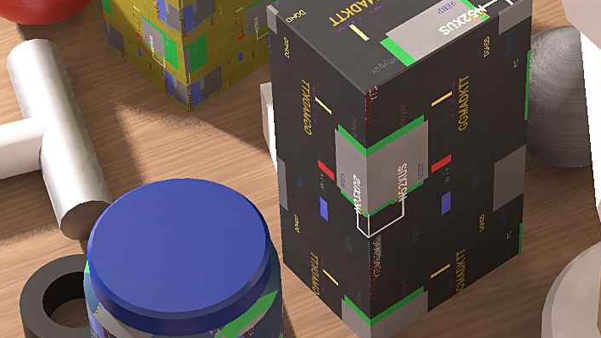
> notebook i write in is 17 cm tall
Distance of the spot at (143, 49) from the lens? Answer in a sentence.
I'd estimate 120.7 cm.
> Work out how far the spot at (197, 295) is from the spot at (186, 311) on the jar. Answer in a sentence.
My estimate is 0.9 cm.
